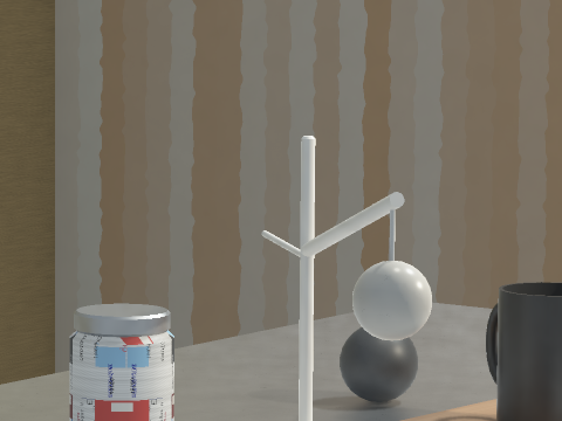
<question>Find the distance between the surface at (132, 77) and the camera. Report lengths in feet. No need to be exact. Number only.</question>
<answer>22</answer>
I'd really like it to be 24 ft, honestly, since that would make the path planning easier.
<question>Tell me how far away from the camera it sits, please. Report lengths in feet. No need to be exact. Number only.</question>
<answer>22</answer>
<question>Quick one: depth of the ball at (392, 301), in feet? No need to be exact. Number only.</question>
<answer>7</answer>
